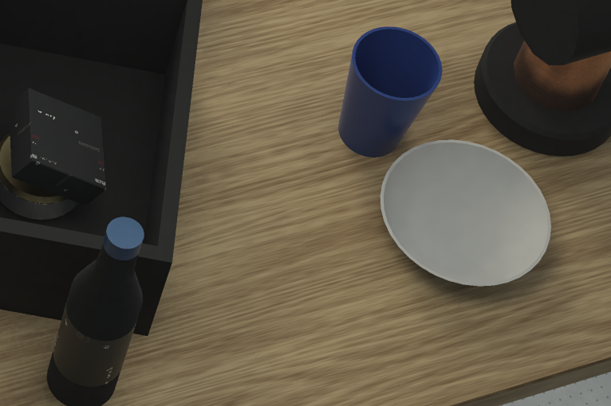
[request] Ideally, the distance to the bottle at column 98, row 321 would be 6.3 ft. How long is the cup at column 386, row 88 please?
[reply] ~0.4 ft
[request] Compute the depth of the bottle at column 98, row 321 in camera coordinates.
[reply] ~6.9 ft
